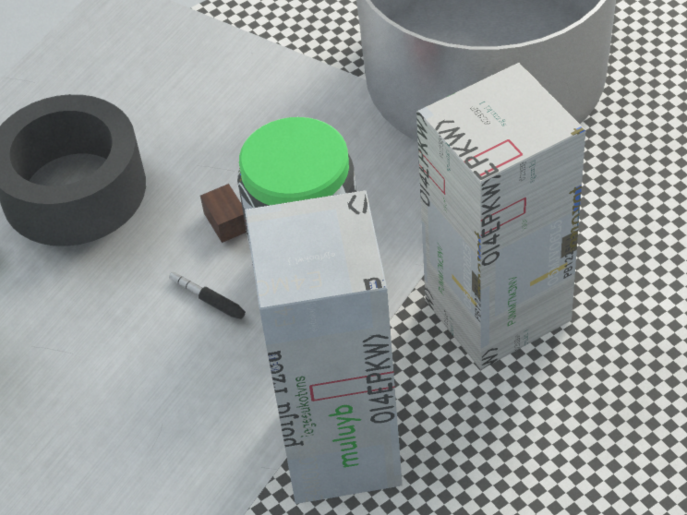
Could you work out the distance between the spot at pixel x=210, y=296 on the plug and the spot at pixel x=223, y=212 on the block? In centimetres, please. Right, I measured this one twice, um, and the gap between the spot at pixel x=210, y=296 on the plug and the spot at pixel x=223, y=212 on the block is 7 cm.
7 cm
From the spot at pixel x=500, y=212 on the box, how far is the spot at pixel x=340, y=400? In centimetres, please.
15 cm
